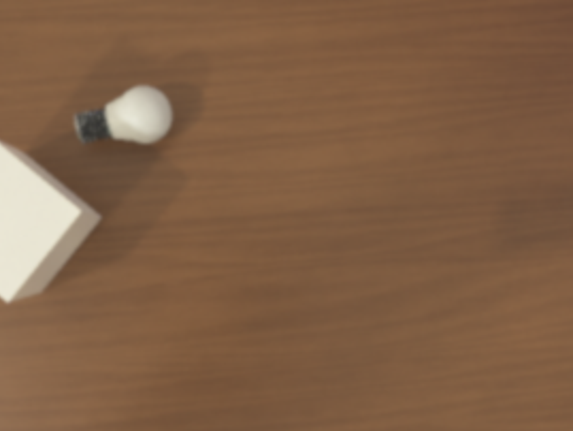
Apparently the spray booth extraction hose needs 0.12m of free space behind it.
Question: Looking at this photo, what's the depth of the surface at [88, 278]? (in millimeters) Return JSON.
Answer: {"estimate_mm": 243}

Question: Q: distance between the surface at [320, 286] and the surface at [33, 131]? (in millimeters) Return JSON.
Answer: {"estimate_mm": 148}

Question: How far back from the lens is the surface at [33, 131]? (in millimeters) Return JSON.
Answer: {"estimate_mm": 243}

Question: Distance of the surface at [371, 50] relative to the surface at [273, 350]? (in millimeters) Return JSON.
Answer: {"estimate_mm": 144}

